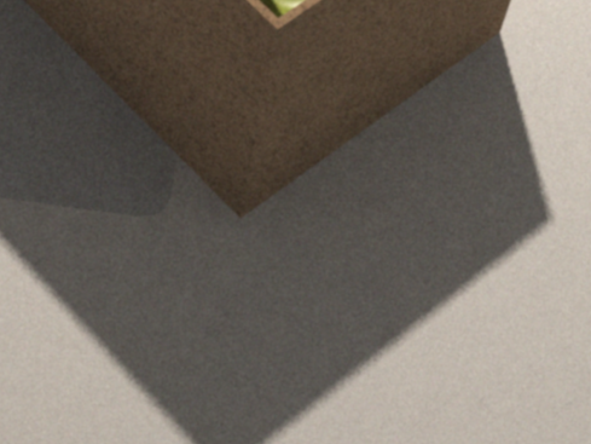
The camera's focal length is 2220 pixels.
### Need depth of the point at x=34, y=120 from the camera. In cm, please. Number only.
120

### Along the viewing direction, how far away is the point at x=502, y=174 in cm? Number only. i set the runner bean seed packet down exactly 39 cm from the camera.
122

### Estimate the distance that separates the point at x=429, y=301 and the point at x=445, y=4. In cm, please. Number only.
16

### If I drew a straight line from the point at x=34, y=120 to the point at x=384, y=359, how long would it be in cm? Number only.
23

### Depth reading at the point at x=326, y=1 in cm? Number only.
106

